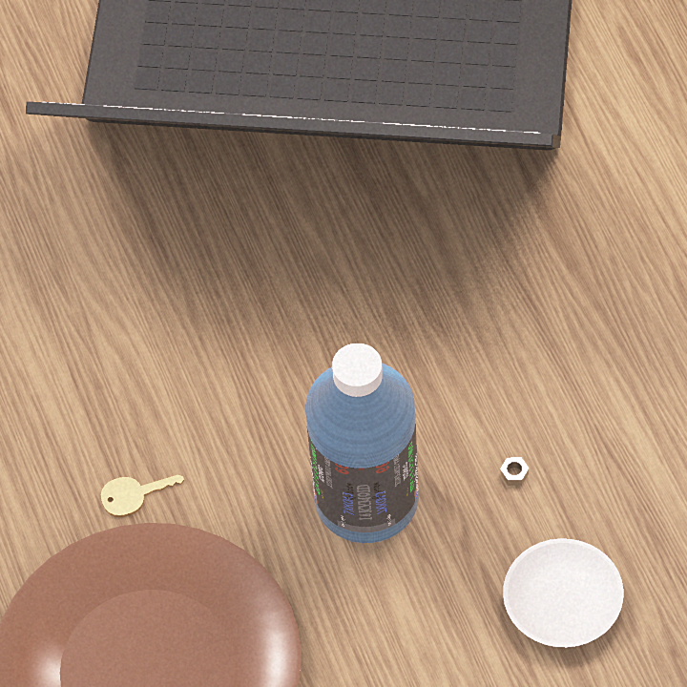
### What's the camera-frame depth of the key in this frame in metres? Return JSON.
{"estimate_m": 2.14}

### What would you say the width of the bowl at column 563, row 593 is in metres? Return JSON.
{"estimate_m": 0.08}

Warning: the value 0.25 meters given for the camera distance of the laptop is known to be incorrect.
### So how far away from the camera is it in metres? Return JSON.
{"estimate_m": 2.3}

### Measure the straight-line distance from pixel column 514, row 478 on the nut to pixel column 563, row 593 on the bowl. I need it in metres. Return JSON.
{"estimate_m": 0.09}

